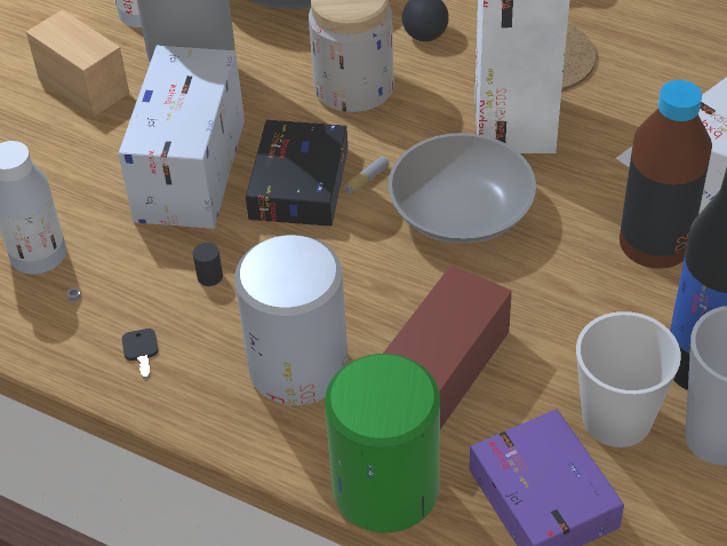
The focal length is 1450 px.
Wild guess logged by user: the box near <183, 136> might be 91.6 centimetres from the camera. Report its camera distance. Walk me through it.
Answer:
Actual size ~ 15.0 cm
Edge pixels: (157, 223), (205, 49)
Size in pixels = sqrt((205 - 157)**2 + (223 - 49)**2) = 180 px
Depth = focal length * actual size / size in pixels = 1450 * 15.0 / 180 = 120.8 cm
